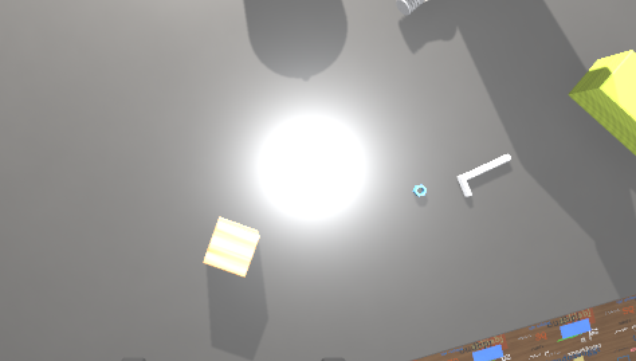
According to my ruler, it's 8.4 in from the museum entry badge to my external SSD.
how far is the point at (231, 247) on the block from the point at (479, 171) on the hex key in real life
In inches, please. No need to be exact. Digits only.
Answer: 9
